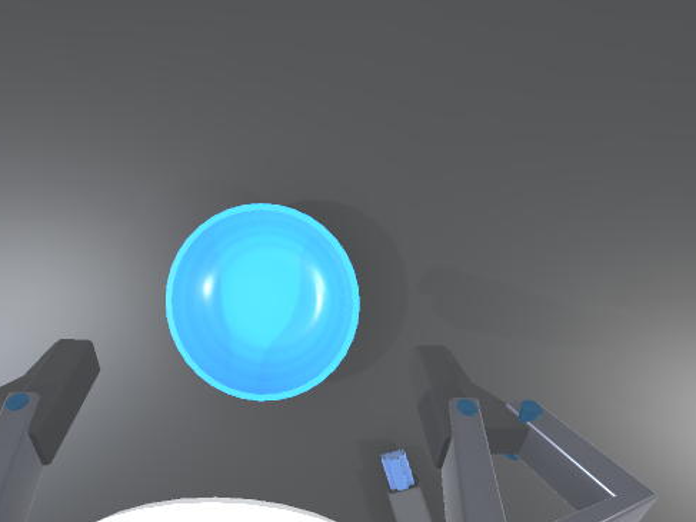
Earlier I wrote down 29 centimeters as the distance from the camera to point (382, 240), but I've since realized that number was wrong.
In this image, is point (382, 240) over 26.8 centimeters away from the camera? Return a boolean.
False
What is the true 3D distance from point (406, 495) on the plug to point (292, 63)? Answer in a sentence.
The Euclidean distance from point (406, 495) on the plug to point (292, 63) measures 22 centimeters.
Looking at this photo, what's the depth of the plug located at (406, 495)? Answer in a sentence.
The camera is separated from the plug located at (406, 495) by 21.1 centimeters.
